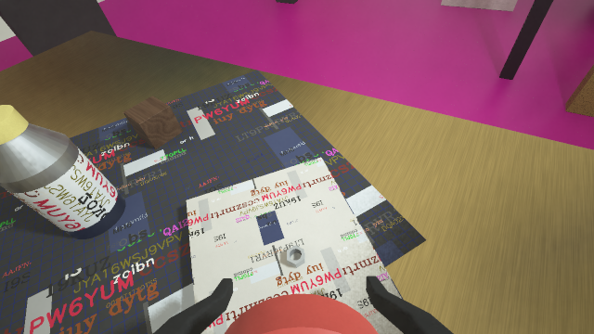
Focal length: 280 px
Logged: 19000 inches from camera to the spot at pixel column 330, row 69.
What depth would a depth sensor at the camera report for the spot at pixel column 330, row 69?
It looks closer to 84.6 inches, so I'd double-check that 19000 inches.

